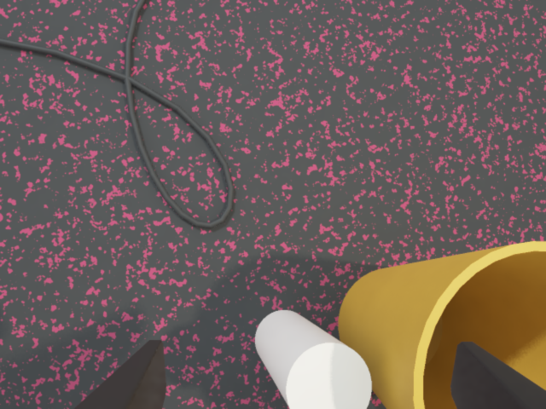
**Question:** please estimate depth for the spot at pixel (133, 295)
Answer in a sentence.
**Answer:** I'd estimate 227 millimeters.

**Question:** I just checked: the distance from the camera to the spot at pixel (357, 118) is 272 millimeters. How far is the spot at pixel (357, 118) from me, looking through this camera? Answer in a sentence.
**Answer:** The depth is 272 millimeters.

